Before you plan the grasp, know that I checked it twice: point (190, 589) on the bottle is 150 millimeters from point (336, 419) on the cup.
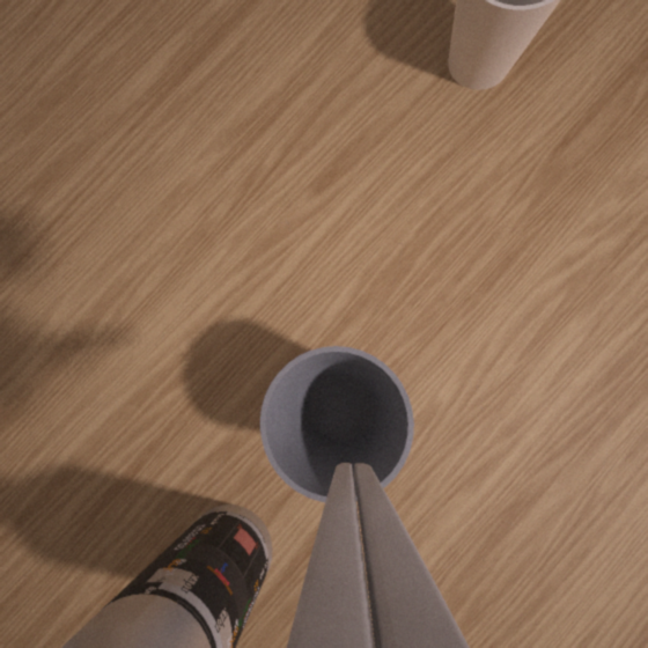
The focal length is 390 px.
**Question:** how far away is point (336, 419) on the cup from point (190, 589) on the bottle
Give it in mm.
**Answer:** 150 millimeters.

